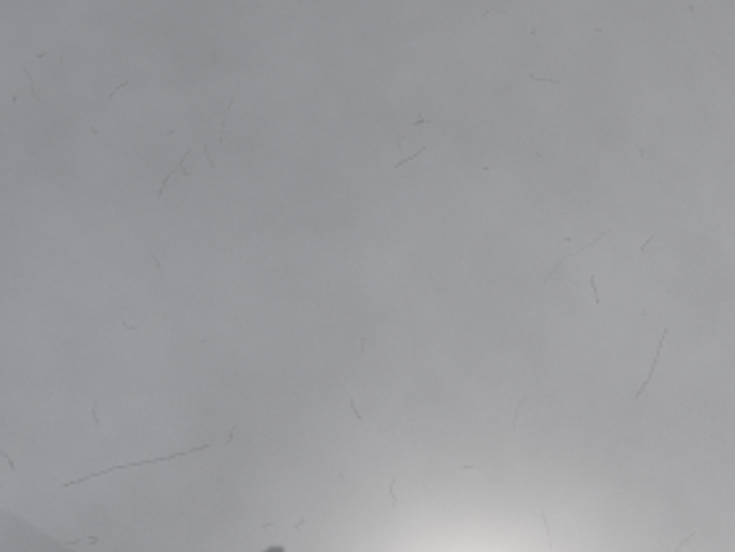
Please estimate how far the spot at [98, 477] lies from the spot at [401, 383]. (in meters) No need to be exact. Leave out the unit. 0.09
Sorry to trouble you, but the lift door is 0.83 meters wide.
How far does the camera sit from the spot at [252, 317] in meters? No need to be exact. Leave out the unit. 0.26
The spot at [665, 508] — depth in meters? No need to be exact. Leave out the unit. 0.27
